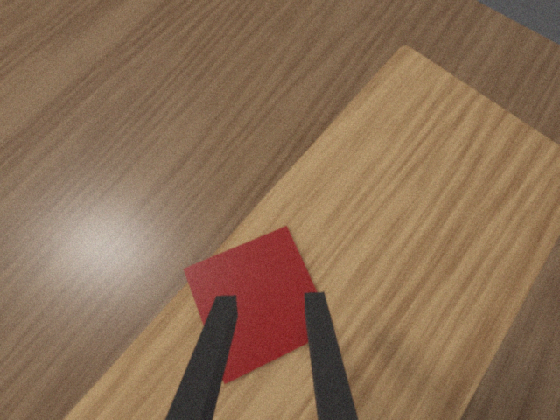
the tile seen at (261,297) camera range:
9.7 inches
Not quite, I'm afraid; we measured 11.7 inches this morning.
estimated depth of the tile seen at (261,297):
11.7 inches
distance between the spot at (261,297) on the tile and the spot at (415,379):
6.3 inches
